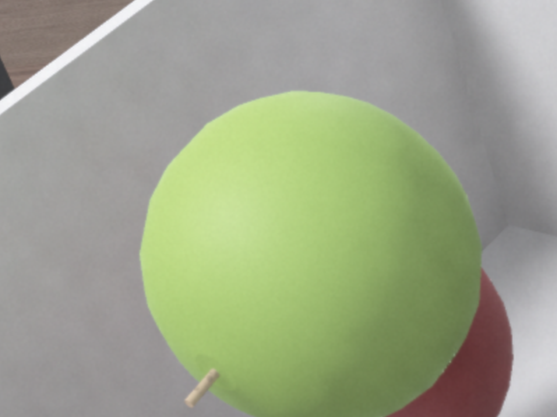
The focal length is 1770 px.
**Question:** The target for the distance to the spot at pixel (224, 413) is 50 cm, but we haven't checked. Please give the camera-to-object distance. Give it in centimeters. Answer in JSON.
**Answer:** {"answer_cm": 58.2}

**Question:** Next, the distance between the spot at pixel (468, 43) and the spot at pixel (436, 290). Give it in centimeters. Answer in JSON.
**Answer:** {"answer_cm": 23.7}

